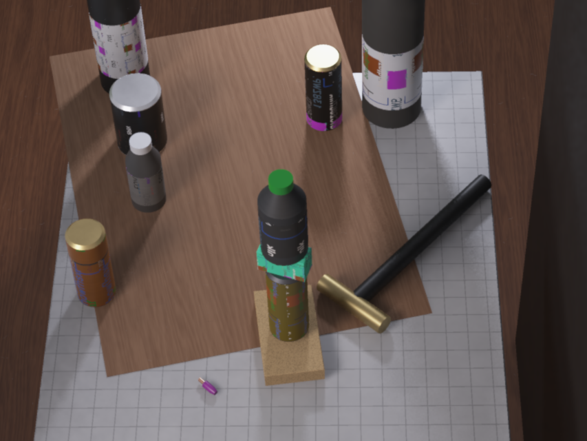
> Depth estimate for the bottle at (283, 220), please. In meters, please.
Roughly 2.09 m.
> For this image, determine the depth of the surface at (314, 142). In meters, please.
2.55 m.
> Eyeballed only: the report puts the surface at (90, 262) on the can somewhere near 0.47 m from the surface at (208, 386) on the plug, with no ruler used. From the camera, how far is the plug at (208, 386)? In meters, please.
It's 2.28 m away.
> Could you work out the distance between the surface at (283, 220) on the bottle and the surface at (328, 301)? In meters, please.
Just about 0.3 m.
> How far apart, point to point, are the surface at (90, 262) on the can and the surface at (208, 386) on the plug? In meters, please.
approx 0.23 m
